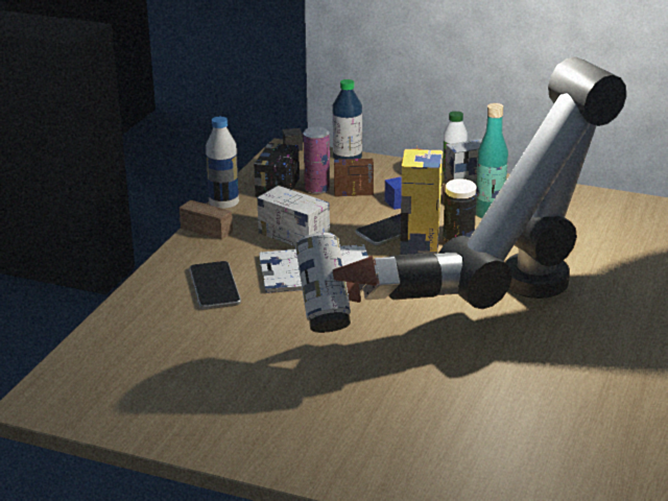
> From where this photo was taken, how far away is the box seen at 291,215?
242 centimetres
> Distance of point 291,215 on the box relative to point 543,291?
50 centimetres
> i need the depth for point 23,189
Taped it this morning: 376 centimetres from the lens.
376 centimetres
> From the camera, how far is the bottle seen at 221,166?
255 centimetres
